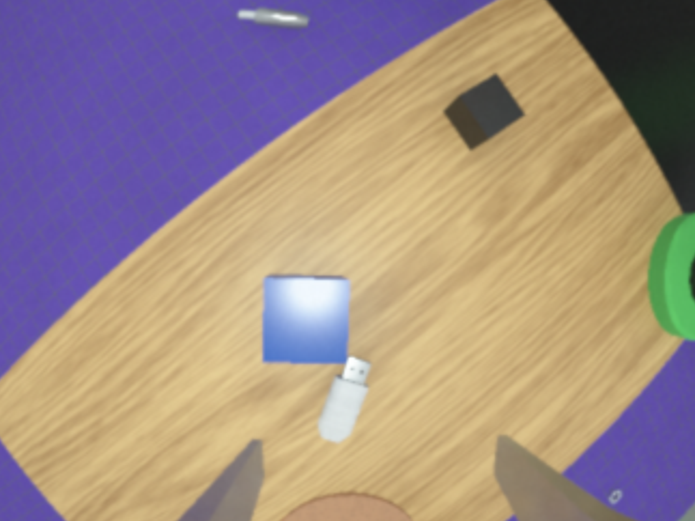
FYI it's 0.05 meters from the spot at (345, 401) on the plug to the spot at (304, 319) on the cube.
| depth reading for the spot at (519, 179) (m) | 0.2 |
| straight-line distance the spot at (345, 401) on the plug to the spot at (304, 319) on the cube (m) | 0.05 |
